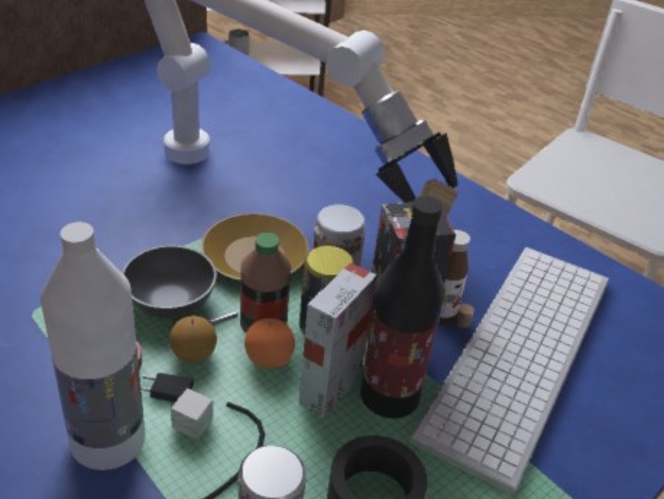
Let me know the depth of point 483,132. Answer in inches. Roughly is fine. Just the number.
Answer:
124
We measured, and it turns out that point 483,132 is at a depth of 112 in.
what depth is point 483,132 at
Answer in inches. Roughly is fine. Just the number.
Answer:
112
